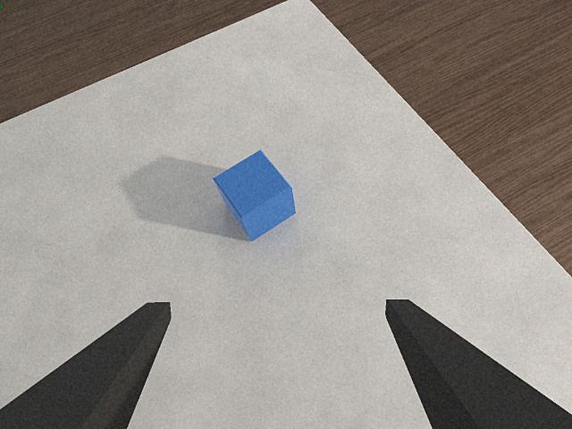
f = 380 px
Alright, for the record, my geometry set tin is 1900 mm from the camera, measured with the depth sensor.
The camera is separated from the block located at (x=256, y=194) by 339 mm.
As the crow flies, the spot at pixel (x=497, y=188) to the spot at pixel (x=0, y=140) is 1138 mm.
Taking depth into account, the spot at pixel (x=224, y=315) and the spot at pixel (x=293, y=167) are 168 mm apart.
